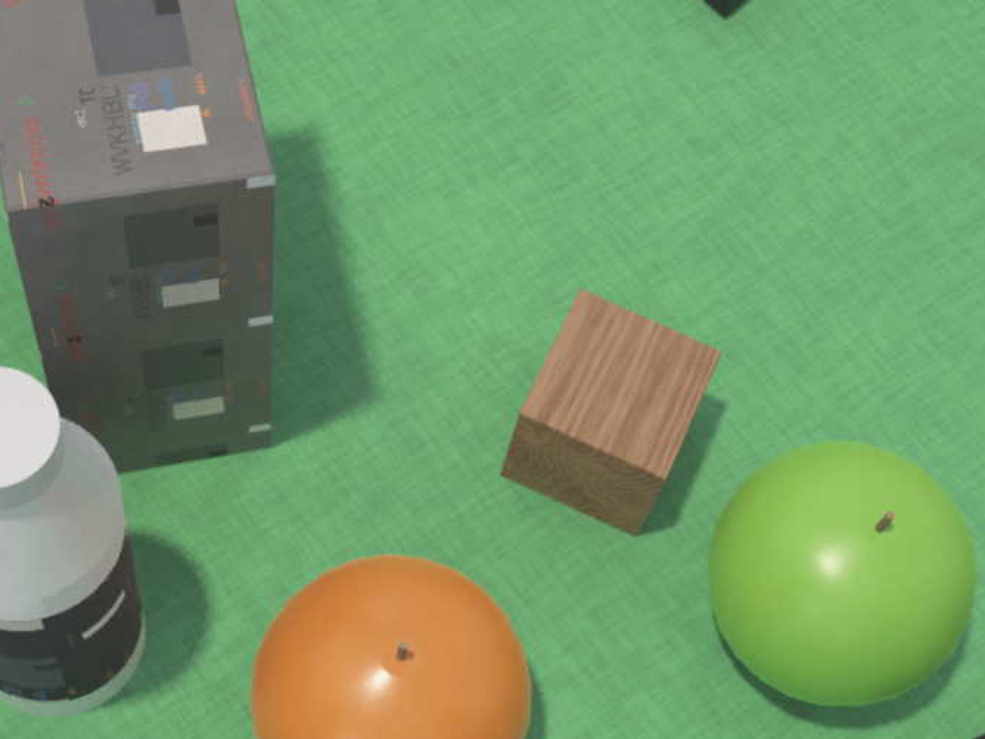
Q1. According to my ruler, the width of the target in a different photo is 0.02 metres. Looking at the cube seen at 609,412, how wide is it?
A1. 0.047 metres wide.

